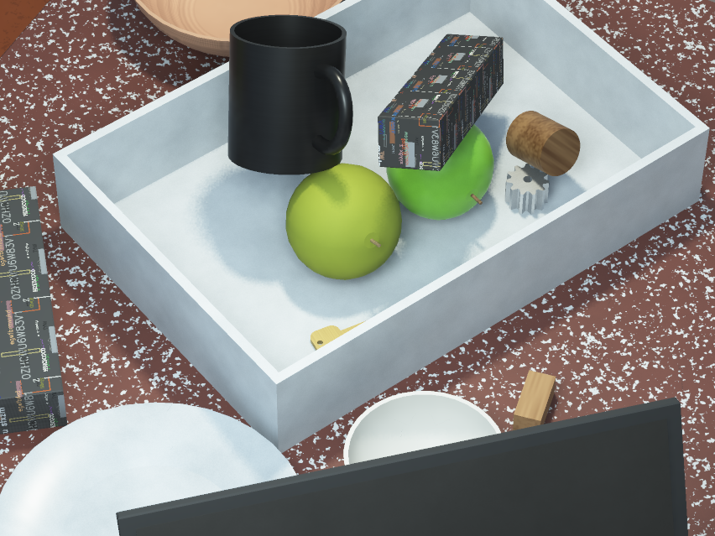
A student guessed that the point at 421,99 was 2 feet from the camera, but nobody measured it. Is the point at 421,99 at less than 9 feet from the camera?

Yes.

